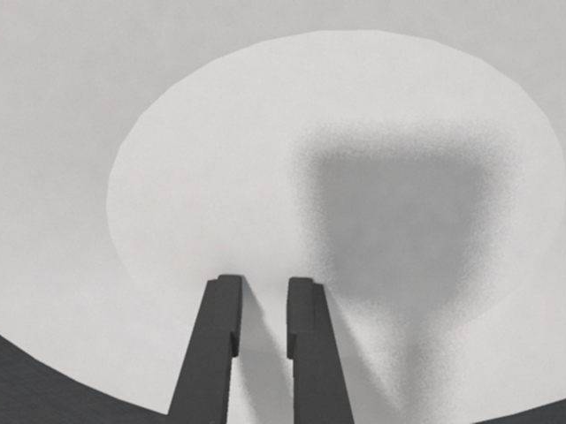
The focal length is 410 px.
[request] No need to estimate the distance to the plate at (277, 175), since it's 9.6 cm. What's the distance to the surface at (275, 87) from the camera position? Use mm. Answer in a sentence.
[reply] It's 81 millimetres away.
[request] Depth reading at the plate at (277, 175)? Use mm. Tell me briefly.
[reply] Depth: 96 millimetres.
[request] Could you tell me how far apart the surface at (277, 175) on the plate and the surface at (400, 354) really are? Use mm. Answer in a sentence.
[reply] I get 90 millimetres.
